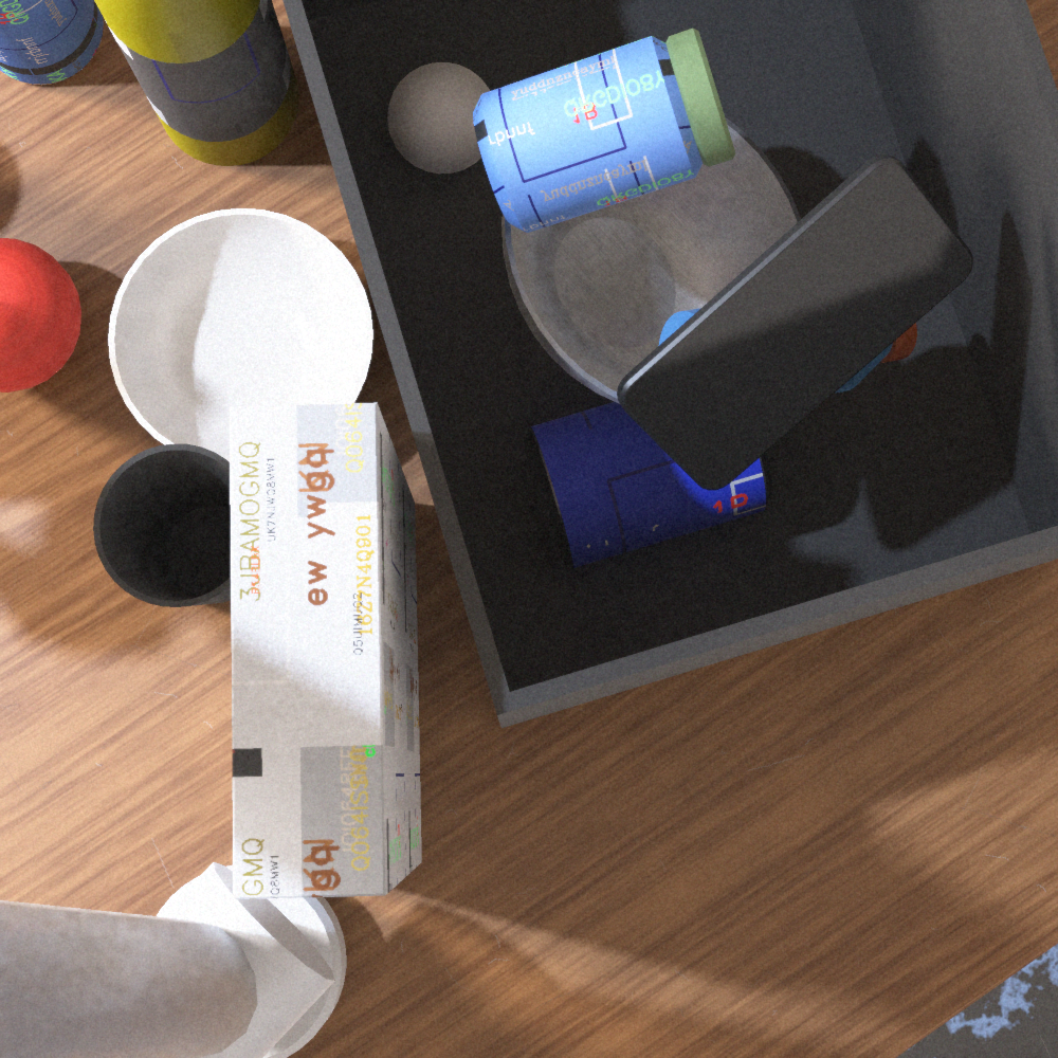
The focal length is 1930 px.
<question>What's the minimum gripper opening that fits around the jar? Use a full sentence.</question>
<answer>In reality, the jar is 0.063 meters wide.</answer>
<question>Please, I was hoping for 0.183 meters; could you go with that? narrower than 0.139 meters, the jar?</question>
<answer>Yes</answer>
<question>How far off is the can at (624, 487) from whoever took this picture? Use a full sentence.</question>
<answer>The distance from the camera to the can at (624, 487) is 0.932 meters.</answer>
